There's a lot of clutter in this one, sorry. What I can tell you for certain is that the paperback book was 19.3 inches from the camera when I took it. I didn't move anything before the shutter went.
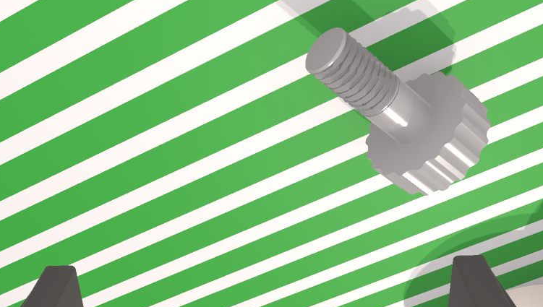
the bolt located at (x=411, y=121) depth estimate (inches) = 7.1
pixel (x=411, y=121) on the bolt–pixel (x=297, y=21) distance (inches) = 1.8
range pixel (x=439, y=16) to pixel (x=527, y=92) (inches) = 1.9
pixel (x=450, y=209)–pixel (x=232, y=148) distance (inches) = 3.8
